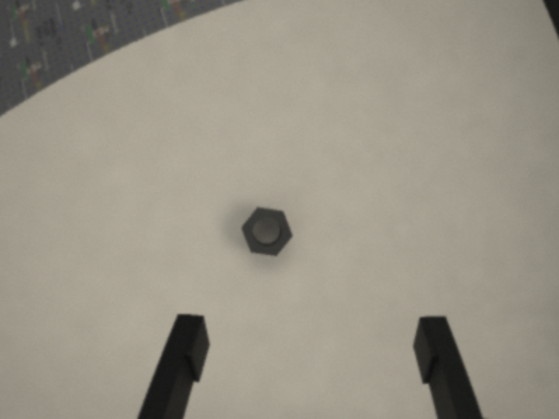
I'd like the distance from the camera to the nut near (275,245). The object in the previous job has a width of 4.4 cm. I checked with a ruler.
27.6 cm.

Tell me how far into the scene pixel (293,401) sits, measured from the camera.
30 cm.

